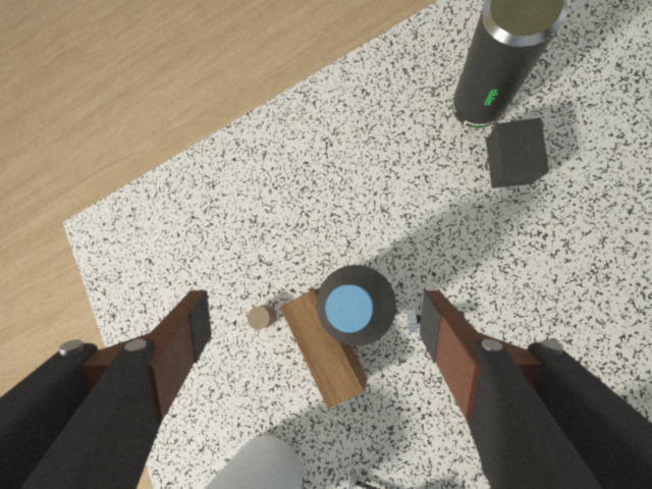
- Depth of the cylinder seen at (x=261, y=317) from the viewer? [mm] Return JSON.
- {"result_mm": 356}
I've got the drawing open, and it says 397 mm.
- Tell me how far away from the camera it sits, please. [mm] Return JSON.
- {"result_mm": 397}
